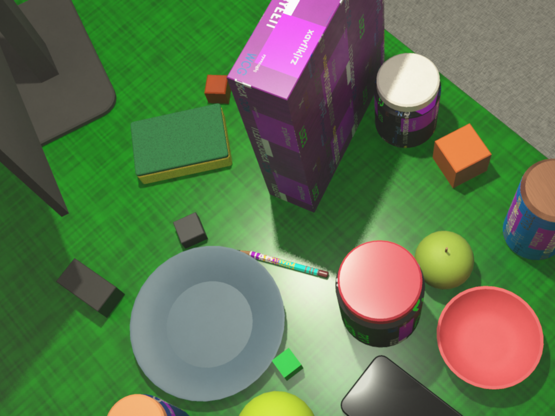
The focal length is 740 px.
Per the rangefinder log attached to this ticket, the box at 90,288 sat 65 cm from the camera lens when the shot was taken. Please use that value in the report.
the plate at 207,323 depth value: 65 cm
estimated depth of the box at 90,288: 65 cm
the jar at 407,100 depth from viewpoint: 62 cm
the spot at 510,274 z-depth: 63 cm
